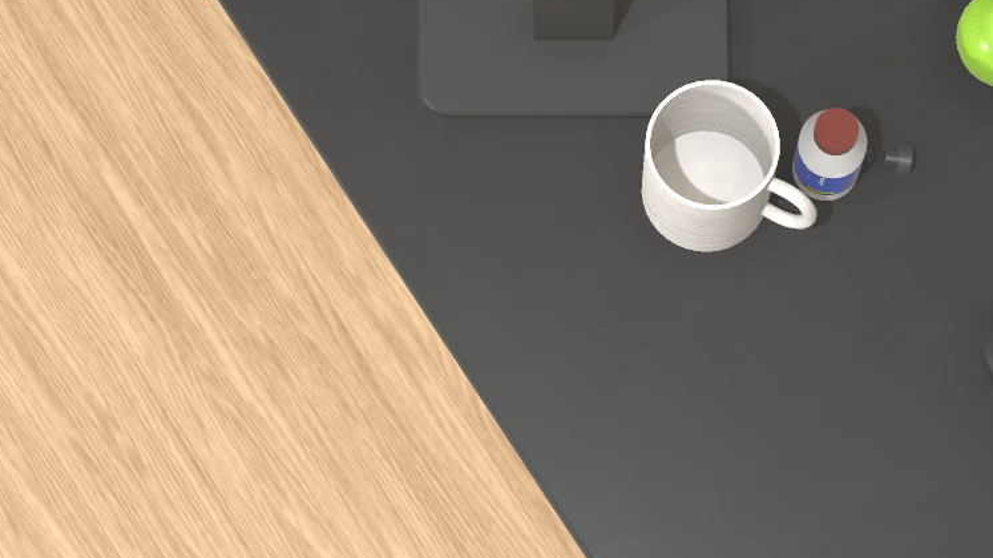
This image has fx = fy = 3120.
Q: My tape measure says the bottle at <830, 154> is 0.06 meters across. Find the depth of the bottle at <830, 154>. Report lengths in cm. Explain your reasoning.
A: True size = 6.0 cm (your figure)
Opposite edges: (798, 143), (860, 164)
Apparent size = √((860 − 798)² + (164 − 143)²) = 65 px
Depth = focal length × true size ÷ apparent size = 3120 × 6.0 ÷ 65 = 288.0 cm
